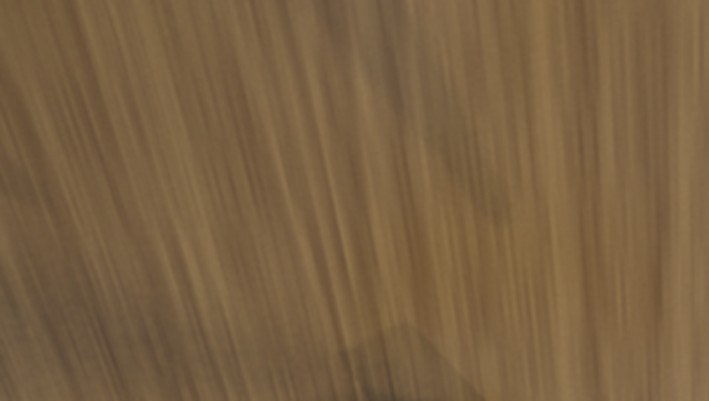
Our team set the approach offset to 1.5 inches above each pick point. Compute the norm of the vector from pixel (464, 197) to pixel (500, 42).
Roughly 1.5 inches
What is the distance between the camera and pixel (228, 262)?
Roughly 6.8 inches
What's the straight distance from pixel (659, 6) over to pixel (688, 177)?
Roughly 1.6 inches
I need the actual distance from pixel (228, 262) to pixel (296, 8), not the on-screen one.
Roughly 2.6 inches
